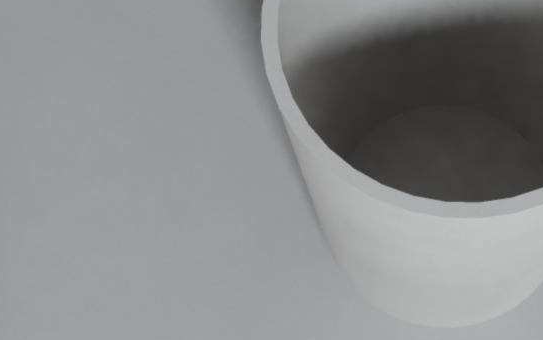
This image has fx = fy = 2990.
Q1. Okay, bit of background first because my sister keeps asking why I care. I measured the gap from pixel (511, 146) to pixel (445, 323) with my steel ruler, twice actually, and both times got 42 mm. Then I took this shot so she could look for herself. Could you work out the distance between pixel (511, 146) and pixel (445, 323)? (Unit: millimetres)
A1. I get 42 mm.

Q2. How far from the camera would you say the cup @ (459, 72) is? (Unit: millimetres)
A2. Depth: 626 mm.

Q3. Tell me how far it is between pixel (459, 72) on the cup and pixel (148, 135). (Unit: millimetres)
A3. I get 69 mm.

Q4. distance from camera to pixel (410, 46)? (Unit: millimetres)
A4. The depth is 614 mm.

